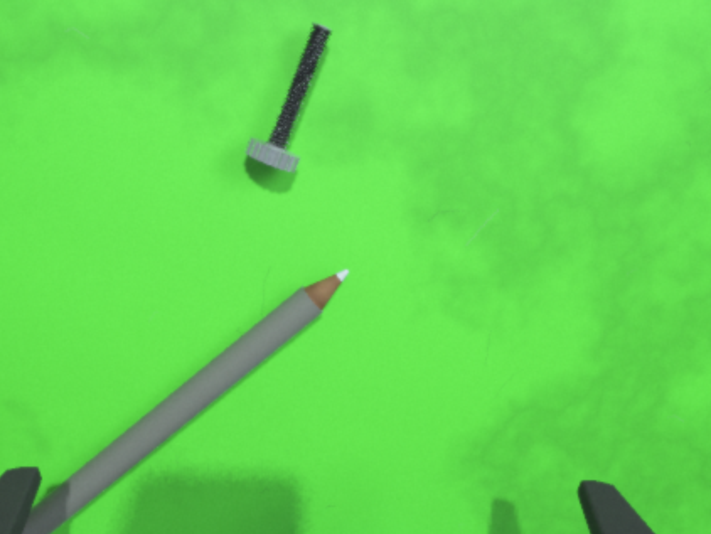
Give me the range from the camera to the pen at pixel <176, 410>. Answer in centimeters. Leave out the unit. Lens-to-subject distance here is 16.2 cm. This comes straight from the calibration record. 16.2
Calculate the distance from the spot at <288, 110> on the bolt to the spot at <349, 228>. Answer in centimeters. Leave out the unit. 3.3
